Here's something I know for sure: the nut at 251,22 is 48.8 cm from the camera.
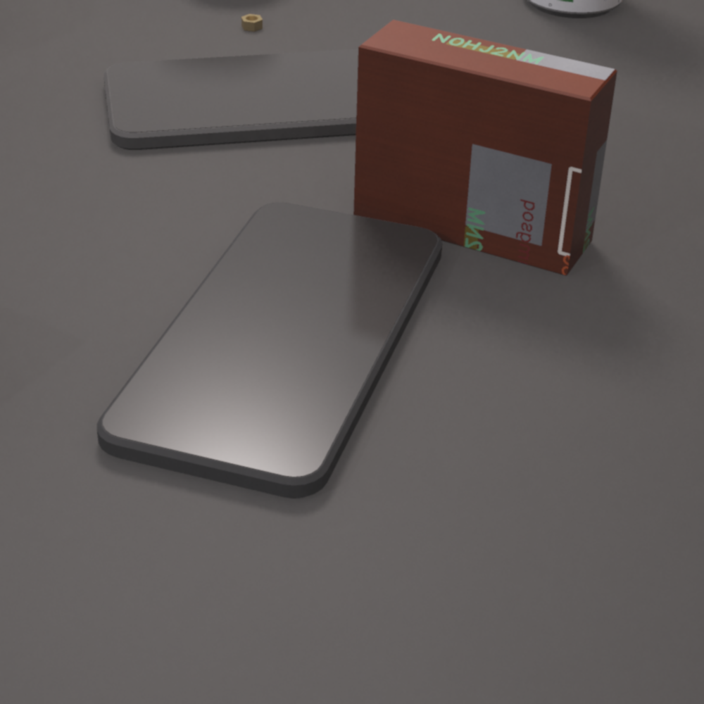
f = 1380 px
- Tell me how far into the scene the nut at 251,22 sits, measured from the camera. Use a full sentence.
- The distance between the lens and the nut at 251,22 is 48.8 cm.
